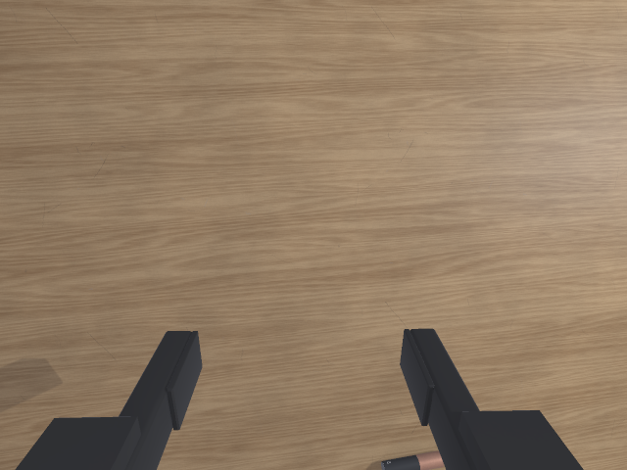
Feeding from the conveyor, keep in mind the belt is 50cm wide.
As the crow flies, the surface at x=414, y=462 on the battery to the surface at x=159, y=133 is 29cm.
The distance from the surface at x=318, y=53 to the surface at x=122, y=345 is 23cm.
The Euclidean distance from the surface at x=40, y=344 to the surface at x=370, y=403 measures 22cm.
